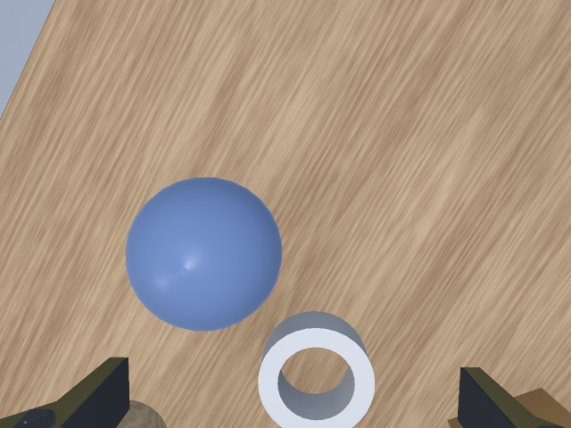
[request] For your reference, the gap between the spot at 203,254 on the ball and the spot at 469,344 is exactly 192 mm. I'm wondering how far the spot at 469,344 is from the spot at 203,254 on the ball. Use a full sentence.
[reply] Measured point to point, the spot at 203,254 on the ball and the spot at 469,344 are 192 mm apart.
